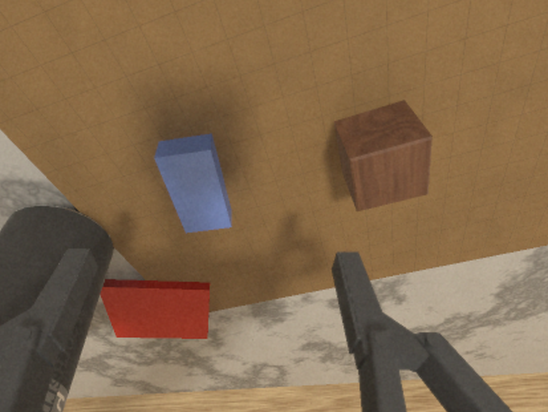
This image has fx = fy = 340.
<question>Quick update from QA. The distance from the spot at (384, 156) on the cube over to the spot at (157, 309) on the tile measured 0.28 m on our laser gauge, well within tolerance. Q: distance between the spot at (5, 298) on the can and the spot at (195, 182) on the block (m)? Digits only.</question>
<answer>0.134</answer>
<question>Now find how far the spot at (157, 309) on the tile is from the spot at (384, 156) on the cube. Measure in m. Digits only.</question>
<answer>0.28</answer>
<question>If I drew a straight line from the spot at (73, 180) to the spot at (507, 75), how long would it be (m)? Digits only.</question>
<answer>0.293</answer>
